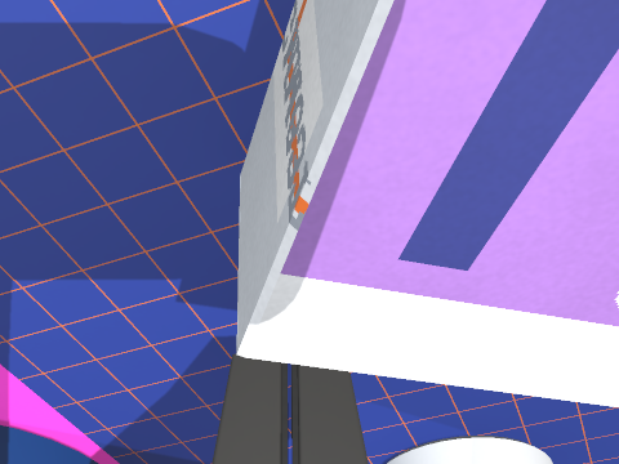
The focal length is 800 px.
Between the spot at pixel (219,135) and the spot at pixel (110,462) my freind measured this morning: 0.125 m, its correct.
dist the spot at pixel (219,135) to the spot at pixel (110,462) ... 0.125 m
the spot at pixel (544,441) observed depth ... 0.219 m
